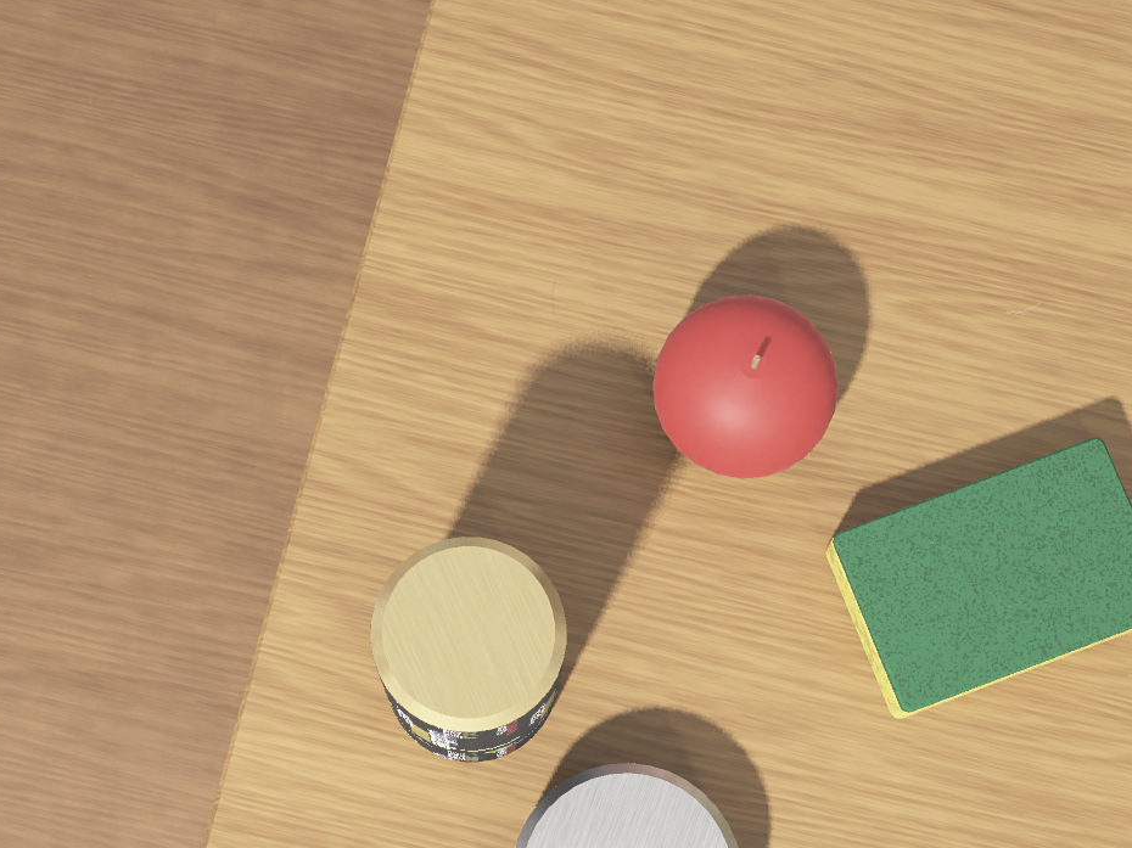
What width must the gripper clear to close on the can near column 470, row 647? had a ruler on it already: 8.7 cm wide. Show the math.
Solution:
Real span ≈ 8.7 cm (from the question)
There's nothing to calculate: the width is 8.7 cm.
